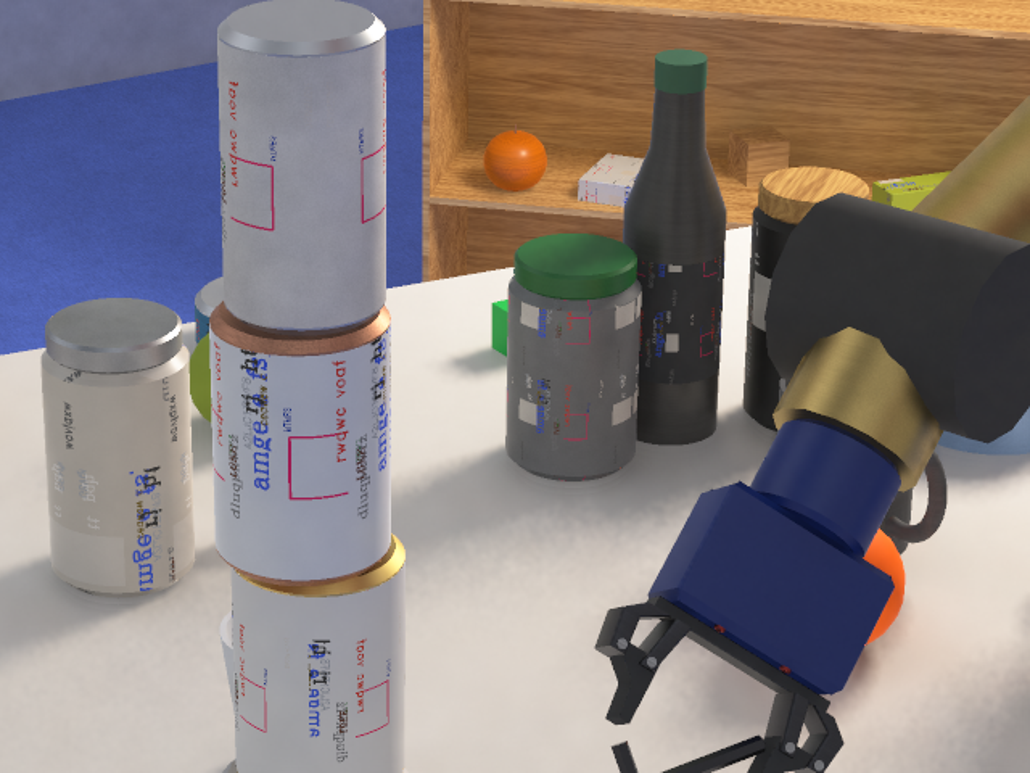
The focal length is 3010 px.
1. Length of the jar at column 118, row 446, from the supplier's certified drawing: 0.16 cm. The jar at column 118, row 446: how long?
0.16 cm can't be right. It looks like about 0.16 meters.
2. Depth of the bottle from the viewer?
1.74 meters.
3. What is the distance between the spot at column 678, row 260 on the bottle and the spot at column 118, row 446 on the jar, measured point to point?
0.37 meters.
